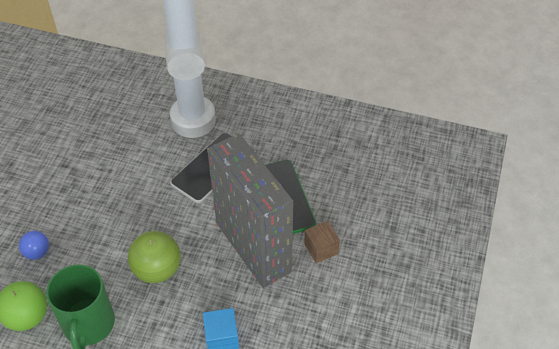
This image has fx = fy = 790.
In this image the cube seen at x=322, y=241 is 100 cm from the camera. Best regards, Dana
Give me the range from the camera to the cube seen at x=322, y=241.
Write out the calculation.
Depth ≈ 100.0 cm, as given
No estimate is needed, so the answer is 100.0 cm.
